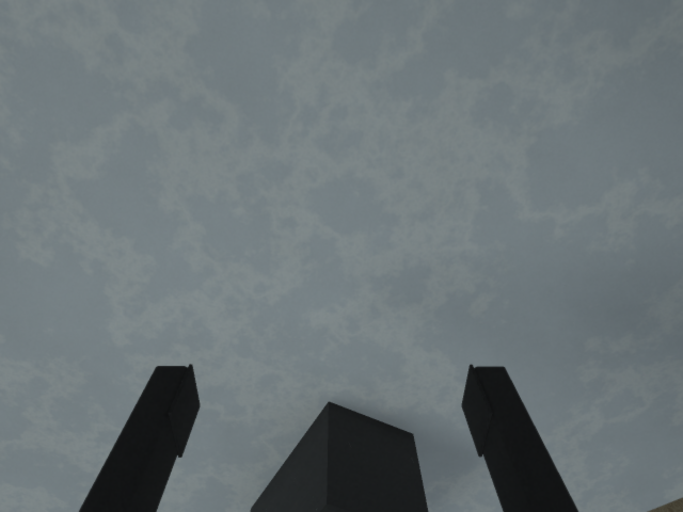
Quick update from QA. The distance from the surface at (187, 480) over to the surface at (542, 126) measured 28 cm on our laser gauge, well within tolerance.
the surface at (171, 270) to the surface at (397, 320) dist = 11 cm
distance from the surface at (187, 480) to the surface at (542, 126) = 28 cm
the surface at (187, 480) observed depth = 27 cm
